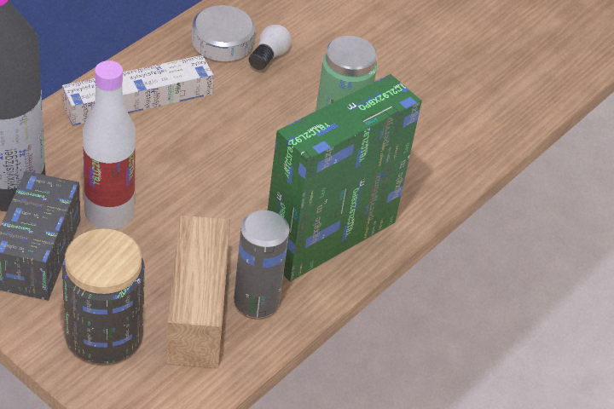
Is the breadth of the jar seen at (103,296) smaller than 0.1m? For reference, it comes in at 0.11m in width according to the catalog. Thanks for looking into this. nope
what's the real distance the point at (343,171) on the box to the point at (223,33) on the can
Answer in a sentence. It comes to 0.52m.
